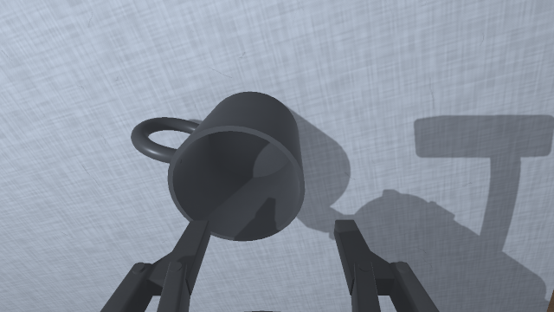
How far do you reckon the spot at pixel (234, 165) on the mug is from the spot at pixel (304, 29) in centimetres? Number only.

12.6

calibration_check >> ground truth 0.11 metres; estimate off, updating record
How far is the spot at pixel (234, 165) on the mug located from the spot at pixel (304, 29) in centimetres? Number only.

11

